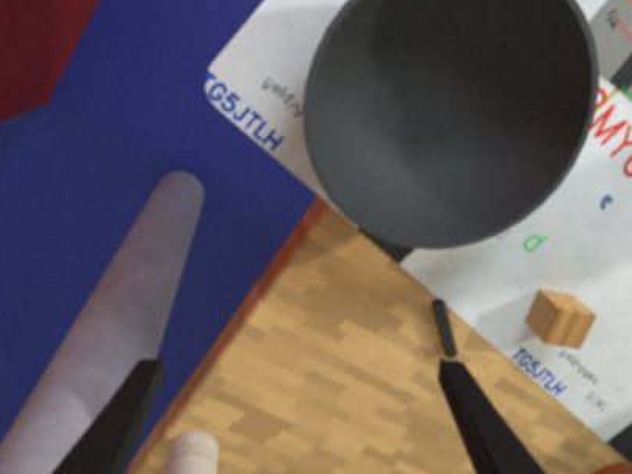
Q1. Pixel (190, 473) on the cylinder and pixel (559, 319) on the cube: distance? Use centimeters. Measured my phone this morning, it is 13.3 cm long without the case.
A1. Somewhere around 23.5 cm.

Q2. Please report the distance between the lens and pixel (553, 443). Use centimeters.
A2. It's roughly 37.4 cm from the lens.

